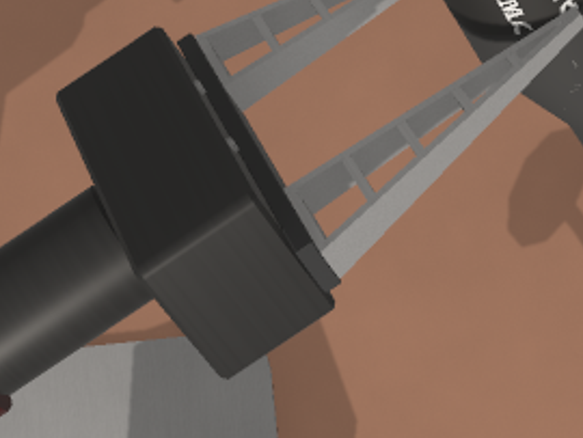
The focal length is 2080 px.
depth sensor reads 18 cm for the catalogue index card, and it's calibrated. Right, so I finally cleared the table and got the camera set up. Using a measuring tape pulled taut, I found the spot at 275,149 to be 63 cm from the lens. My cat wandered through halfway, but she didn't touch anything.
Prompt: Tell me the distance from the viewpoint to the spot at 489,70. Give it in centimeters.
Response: 51.4

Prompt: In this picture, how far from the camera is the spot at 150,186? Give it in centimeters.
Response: 51.3

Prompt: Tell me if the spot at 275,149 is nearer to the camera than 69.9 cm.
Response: Yes

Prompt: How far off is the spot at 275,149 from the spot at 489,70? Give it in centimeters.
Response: 12.9

